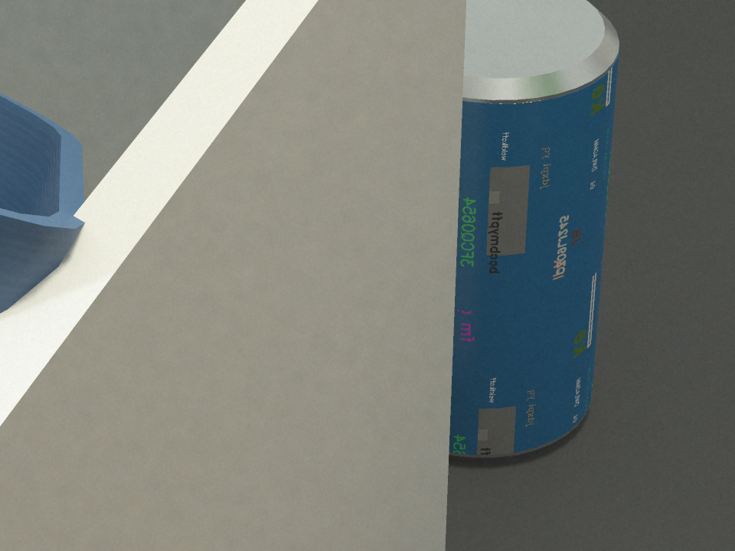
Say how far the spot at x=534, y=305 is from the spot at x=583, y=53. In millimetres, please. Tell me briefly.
Looks like 71mm.
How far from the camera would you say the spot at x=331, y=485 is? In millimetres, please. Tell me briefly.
About 506mm from the camera.
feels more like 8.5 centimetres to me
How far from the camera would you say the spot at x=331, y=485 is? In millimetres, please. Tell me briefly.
Close to 506mm.
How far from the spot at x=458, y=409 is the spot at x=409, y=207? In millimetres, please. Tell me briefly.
Approximately 149mm.
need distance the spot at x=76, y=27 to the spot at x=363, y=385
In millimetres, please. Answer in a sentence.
I'd say 115mm.
